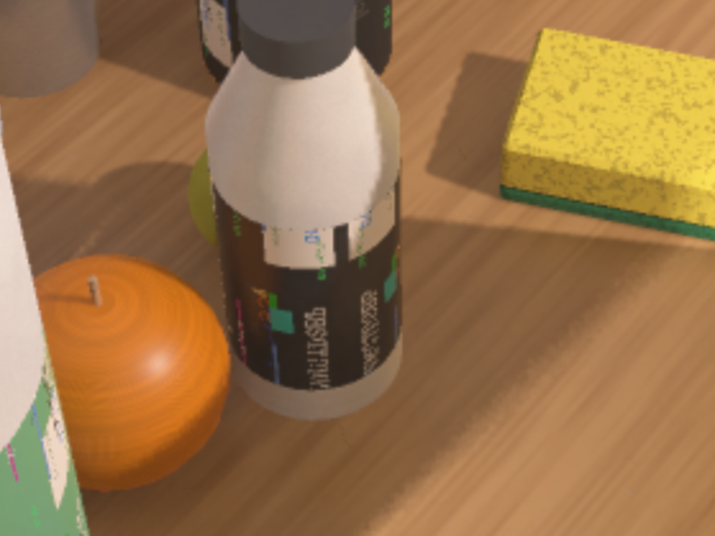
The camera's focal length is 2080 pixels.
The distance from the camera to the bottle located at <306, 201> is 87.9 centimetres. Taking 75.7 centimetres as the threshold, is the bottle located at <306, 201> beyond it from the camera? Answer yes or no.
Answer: yes
